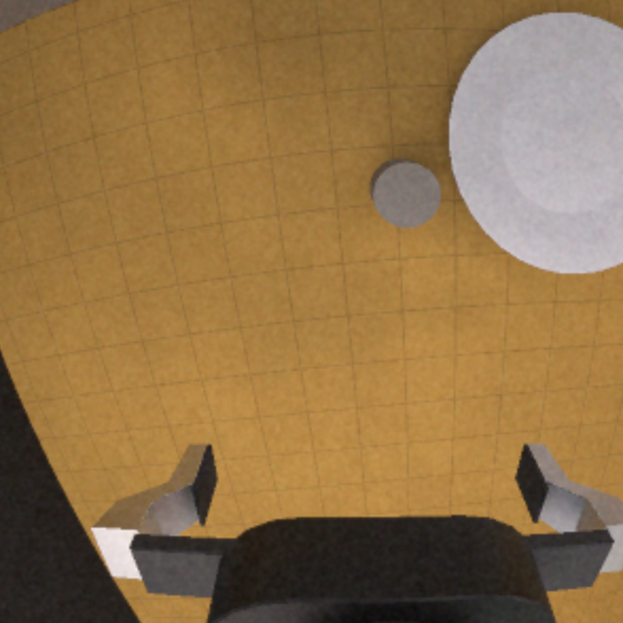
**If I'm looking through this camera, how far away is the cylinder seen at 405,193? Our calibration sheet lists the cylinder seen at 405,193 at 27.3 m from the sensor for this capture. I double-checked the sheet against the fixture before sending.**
27.3 m can't be right. It looks like about 27.3 cm.

